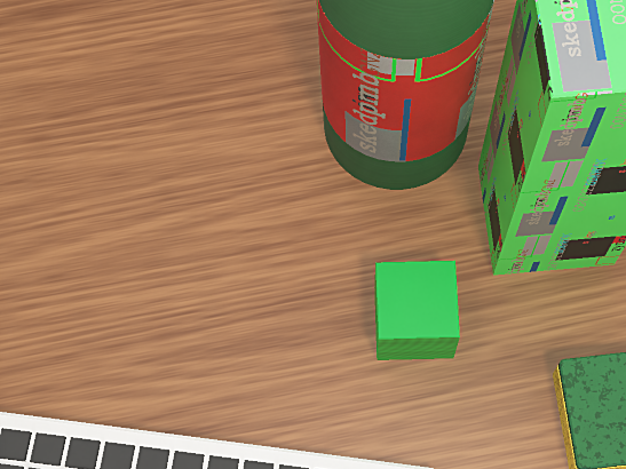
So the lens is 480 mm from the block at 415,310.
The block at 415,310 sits 480 mm from the camera.
